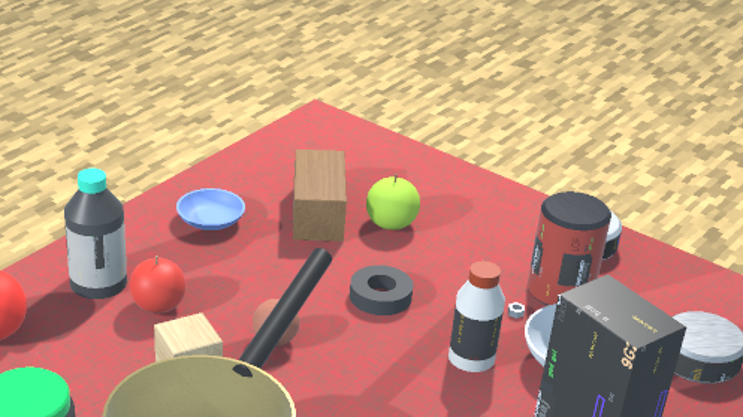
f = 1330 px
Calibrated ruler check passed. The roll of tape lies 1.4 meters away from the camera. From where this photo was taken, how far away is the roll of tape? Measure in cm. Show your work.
Depth ≈ 140.0 cm (your figure)
No estimate is needed, so the answer is 140.0 cm.
